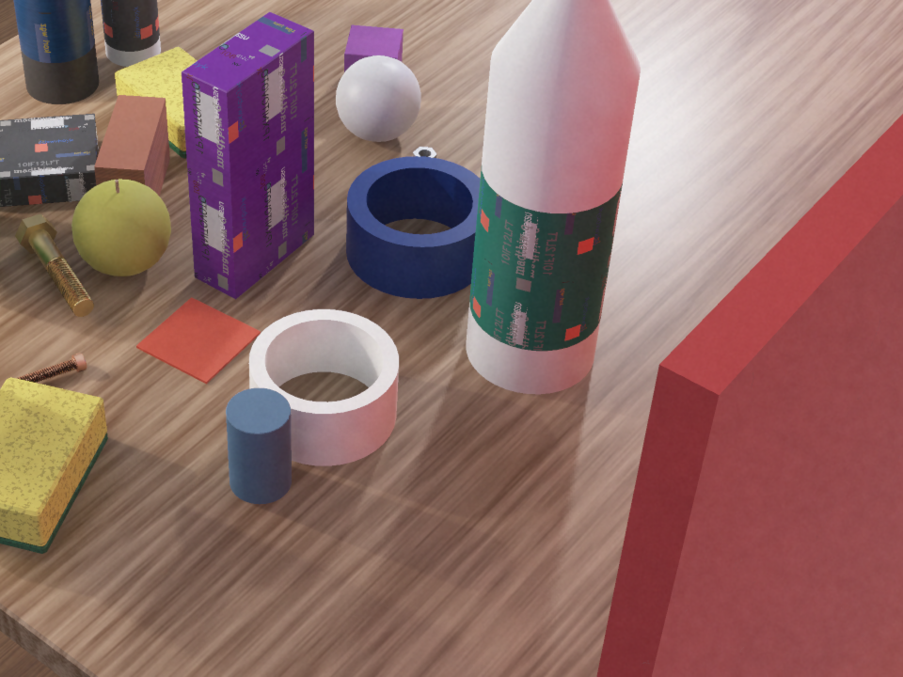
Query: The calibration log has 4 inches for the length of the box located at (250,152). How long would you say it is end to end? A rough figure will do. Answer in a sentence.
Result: The span of the box located at (250,152) along its longest direction is 4 inches.
